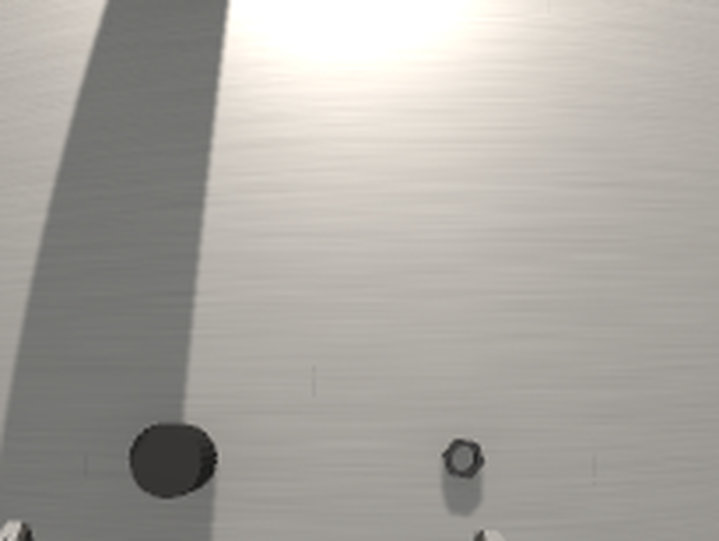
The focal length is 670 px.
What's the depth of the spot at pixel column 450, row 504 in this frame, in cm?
Approximately 22.8 cm.
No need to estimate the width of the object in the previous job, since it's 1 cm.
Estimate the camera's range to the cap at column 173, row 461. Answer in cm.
About 20.8 cm from the camera.
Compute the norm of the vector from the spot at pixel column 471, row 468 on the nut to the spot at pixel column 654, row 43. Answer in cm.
Estimated: 19.5 cm.
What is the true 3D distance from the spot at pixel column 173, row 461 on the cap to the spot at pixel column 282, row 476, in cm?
4.2 cm
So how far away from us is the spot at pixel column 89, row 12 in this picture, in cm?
Somewhere near 27.5 cm.
